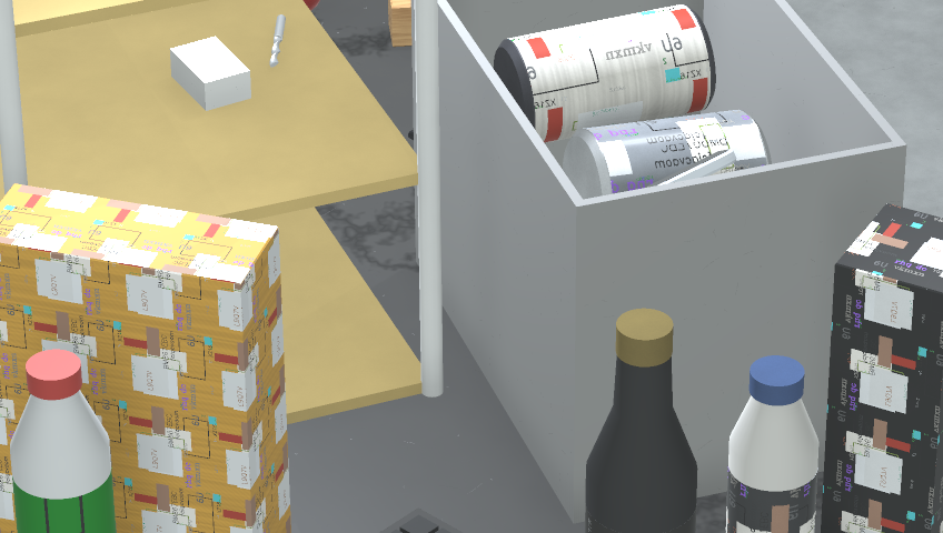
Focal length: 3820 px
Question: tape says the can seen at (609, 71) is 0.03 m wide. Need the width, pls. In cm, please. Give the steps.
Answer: Physical span = 3.0 cm (given)
Answer: 3.0 cm
